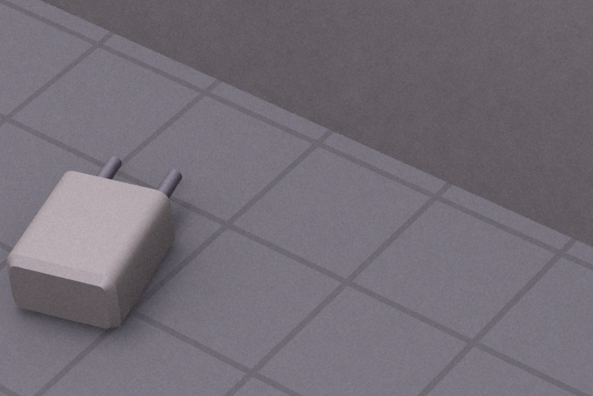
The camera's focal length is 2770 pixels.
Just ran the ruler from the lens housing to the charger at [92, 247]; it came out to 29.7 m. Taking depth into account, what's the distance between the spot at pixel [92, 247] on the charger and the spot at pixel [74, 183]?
1.1 inches

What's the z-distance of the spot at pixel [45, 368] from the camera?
29.5 inches

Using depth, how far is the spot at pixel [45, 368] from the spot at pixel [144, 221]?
1.9 inches

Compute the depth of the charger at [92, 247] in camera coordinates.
I think there's been a mix-up: it looks like 29.7 inches, not 29.7 m.

